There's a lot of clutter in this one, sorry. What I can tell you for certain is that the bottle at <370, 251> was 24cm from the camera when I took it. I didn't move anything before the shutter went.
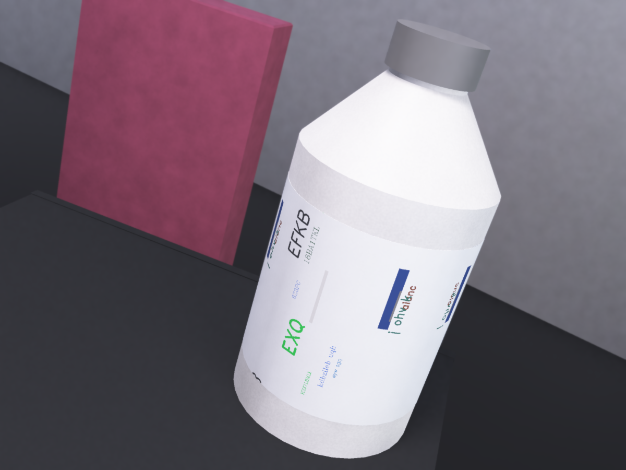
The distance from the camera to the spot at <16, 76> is 528cm.
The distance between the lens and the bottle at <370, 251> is 24cm.
